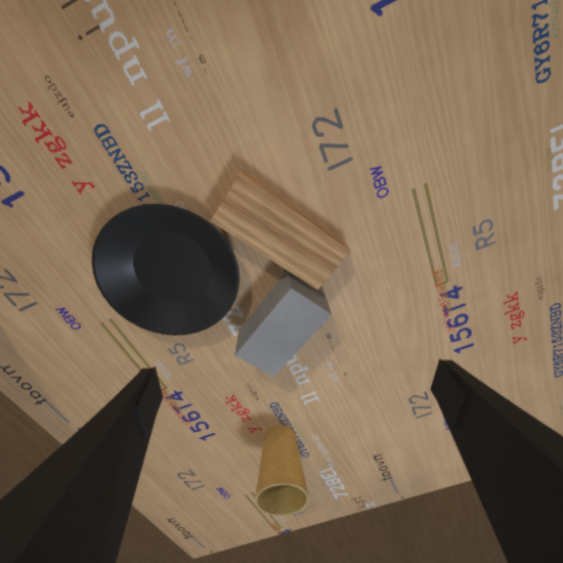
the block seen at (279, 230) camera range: 294 mm
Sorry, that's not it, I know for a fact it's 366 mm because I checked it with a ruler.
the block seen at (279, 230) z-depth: 366 mm
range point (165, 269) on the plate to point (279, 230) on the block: 165 mm
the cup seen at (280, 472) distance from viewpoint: 468 mm
